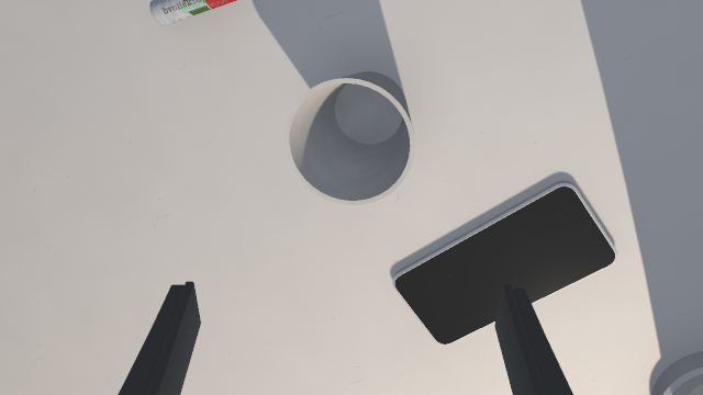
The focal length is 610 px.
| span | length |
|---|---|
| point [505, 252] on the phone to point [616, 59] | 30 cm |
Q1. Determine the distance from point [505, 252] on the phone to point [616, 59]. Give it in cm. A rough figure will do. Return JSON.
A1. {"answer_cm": 30}

